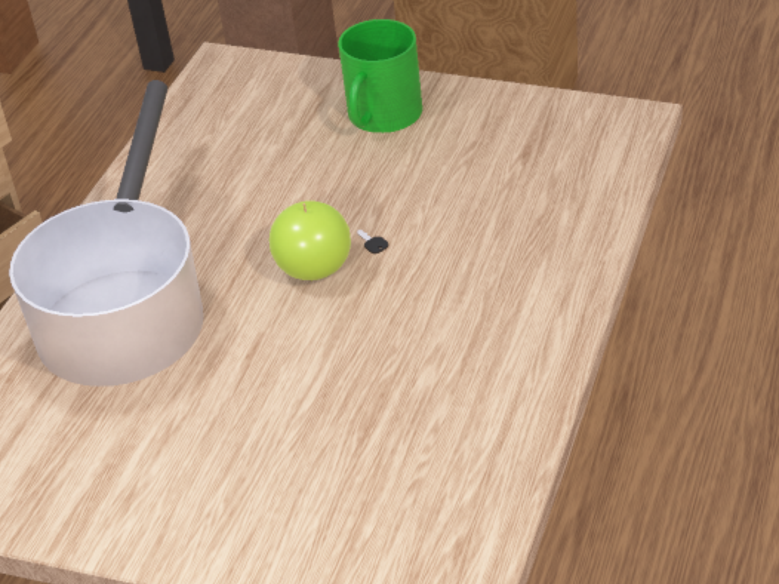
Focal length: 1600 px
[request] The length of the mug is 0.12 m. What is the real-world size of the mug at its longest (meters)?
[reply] The answer is 0.12 m.
